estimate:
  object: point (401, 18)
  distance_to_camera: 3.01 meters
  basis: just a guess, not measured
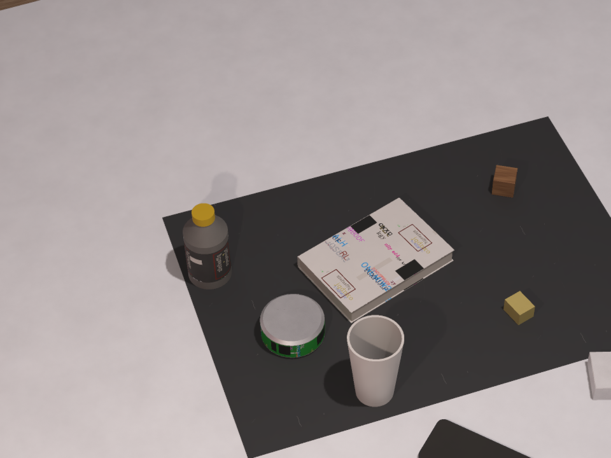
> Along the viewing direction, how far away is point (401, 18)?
2.37 meters.
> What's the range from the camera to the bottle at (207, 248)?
1.96 meters.
